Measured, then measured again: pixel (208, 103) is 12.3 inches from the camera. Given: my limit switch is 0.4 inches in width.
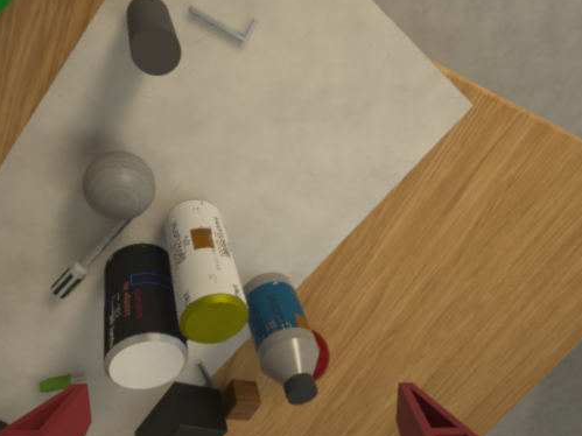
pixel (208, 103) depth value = 12.3 inches
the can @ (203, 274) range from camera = 11.3 inches
